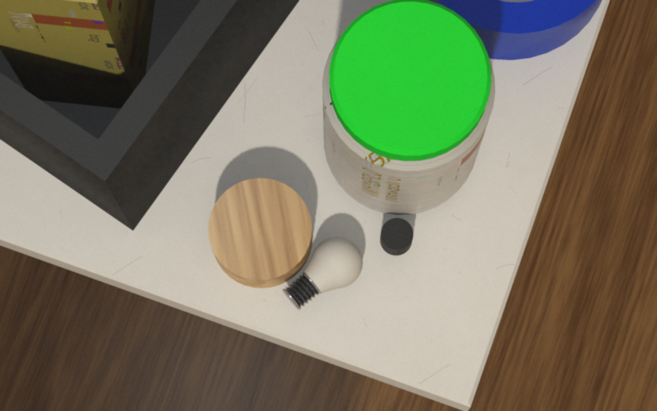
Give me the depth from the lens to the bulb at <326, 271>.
933 millimetres
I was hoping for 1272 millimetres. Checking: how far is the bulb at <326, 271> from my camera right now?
933 millimetres
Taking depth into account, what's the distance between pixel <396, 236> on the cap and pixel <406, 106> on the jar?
118 millimetres
